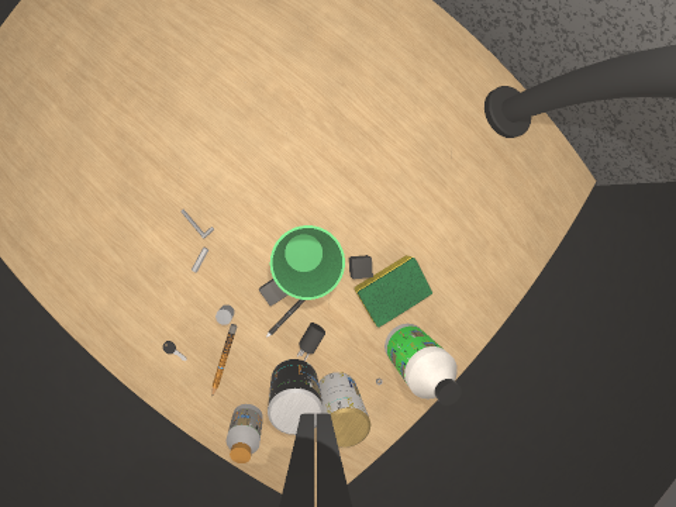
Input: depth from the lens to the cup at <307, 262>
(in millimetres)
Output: 531
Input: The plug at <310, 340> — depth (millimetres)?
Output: 511
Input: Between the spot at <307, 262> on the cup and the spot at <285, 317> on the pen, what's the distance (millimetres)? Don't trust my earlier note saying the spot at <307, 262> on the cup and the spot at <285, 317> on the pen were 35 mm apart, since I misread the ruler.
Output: 89
